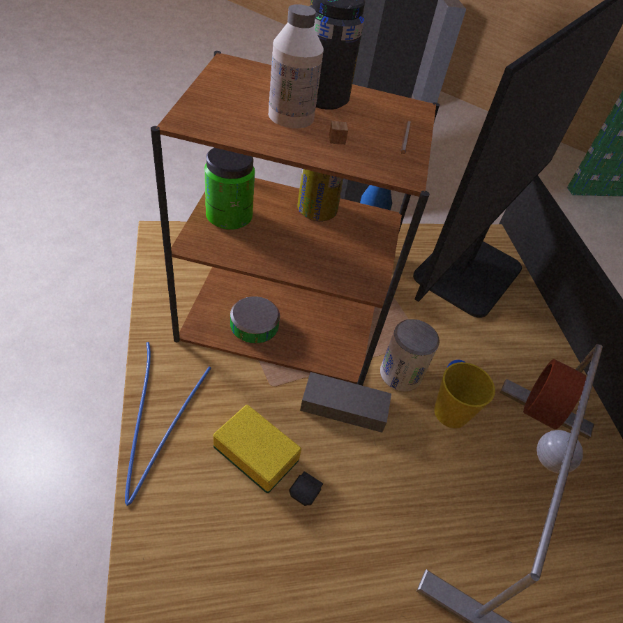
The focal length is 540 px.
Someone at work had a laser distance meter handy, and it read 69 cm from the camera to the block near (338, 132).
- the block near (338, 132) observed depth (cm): 69
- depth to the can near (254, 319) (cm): 97.5
